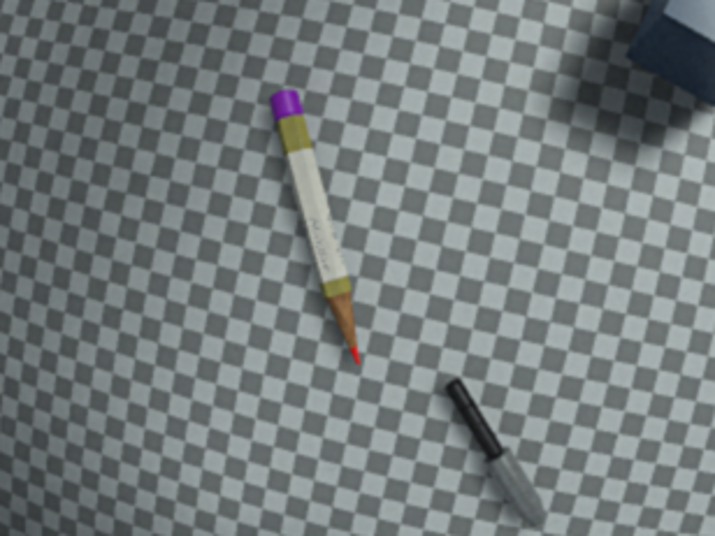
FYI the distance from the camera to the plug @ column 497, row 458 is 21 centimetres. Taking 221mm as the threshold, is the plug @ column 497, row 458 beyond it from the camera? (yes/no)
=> No.
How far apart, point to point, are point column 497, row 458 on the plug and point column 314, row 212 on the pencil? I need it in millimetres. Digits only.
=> 94
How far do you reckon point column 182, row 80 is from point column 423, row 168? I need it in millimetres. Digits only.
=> 87
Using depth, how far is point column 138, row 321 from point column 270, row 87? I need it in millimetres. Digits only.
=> 90
